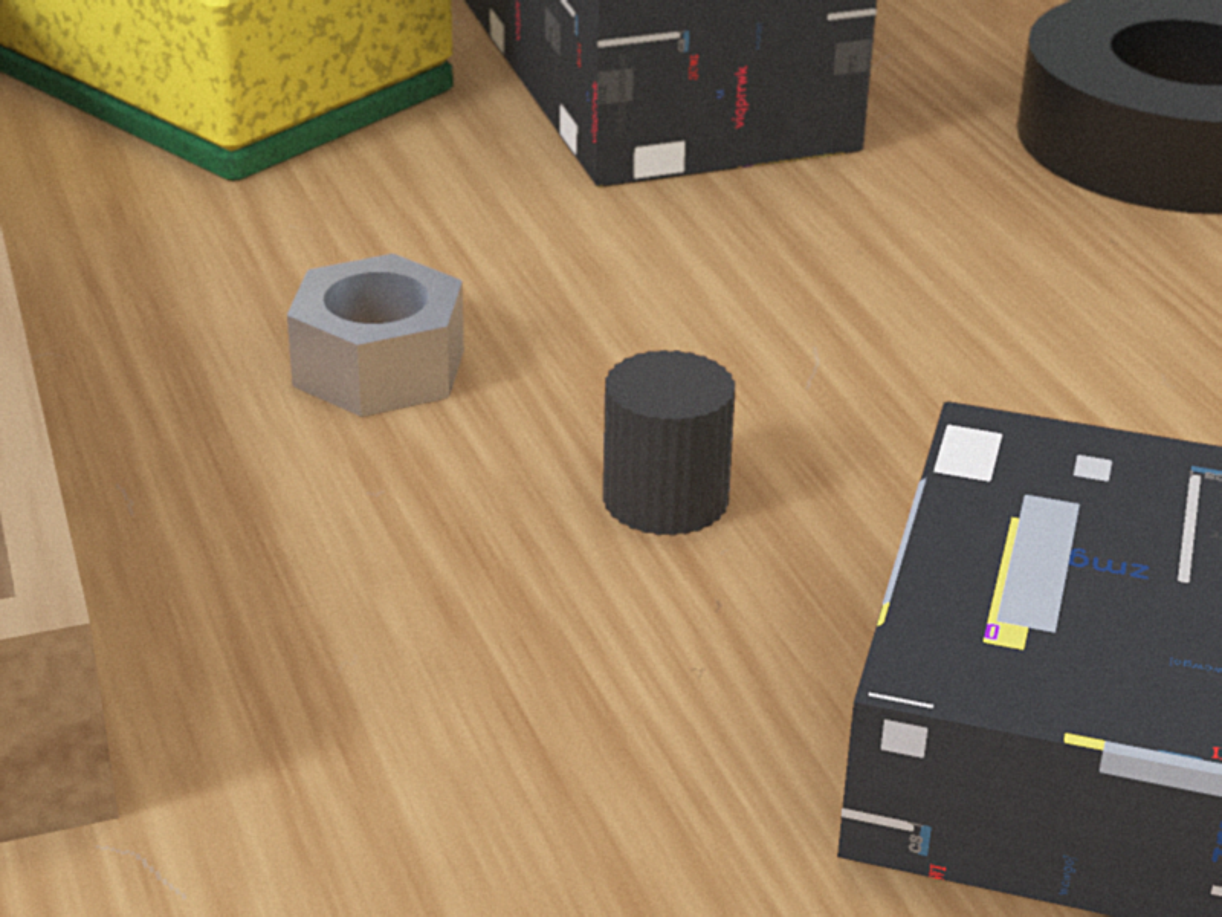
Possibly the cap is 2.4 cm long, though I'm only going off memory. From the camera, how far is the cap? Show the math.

True size: about 2.7 cm
Endpoints: (664, 533), (672, 350)
Size in pixels = sqrt((672 - 664)^2 + (533 - 350)^2) = 183 px
Focal length: about 2170 px
Depth = focal length * true size / size in pixels = 2170 * 2.7 / 183 = 32.0 cm
